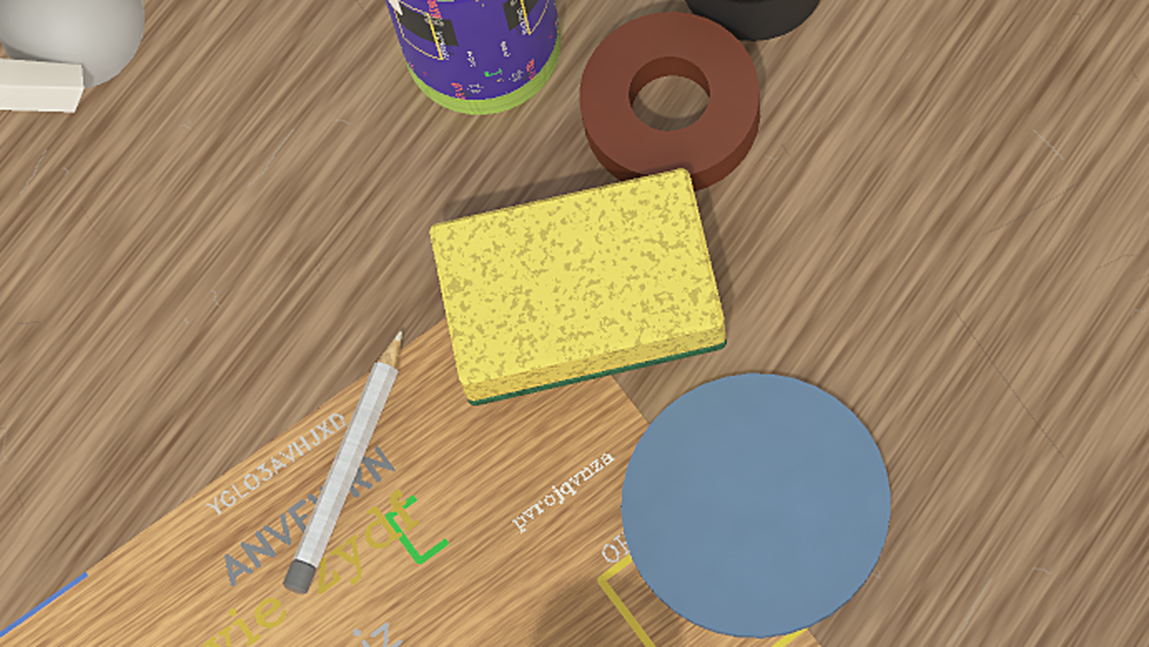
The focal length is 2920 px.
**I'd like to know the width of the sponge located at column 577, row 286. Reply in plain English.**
Just about 71 millimeters.

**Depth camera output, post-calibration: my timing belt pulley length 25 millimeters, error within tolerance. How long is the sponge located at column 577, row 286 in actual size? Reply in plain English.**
101 millimeters, roughly.

